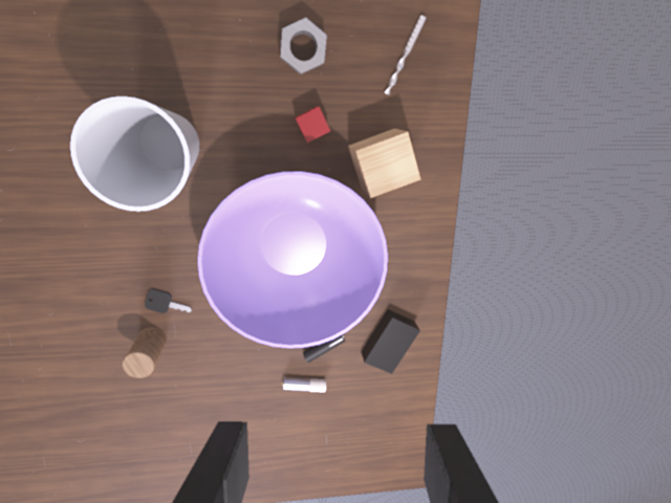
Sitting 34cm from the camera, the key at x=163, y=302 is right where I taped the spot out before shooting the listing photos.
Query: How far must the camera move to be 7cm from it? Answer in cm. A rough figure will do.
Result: Going by the figure you gave, it's 27cm.
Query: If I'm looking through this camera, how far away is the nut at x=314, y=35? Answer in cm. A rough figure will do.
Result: Depth: 28cm.
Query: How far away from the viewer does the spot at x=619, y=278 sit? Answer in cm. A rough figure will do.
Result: The depth is 94cm.
